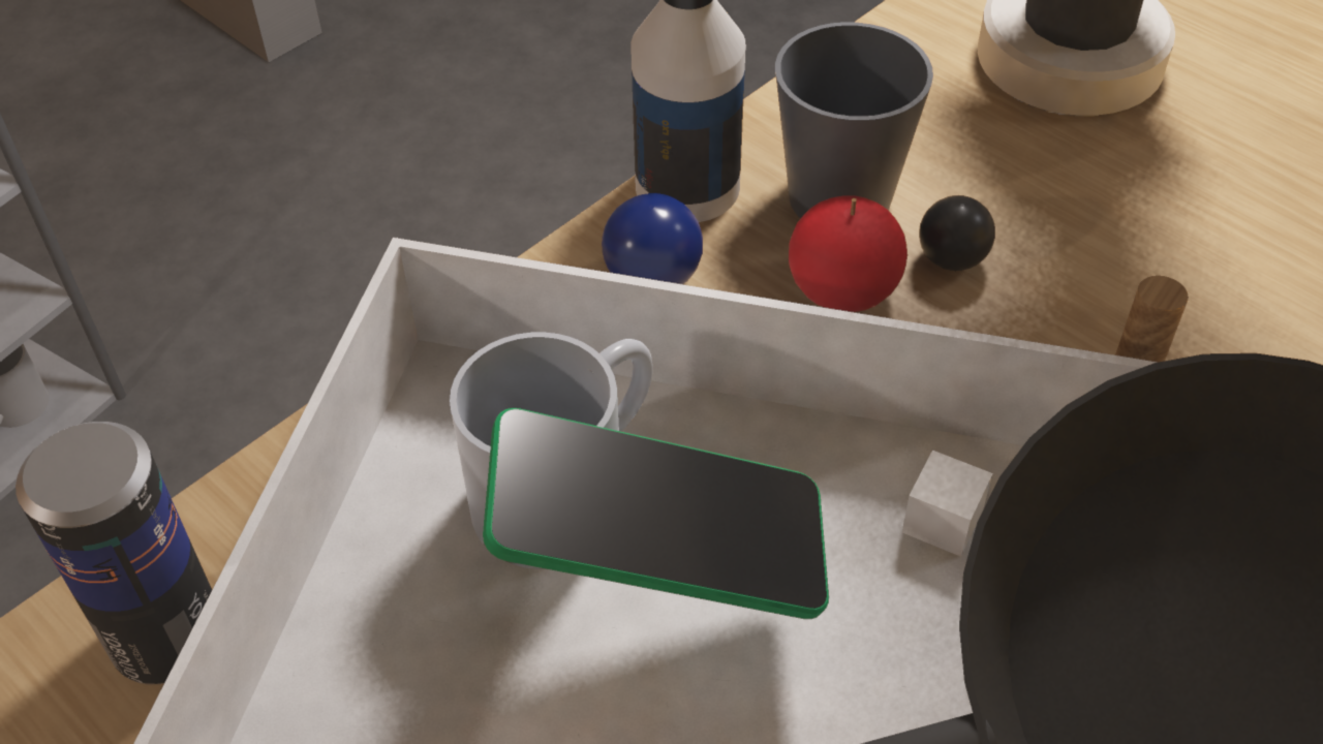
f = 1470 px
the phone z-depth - 62.8 centimeters
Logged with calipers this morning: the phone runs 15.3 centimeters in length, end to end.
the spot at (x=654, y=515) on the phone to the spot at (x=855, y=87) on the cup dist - 34.8 centimeters
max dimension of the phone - 15.3 centimeters
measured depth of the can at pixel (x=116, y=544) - 58.8 centimeters
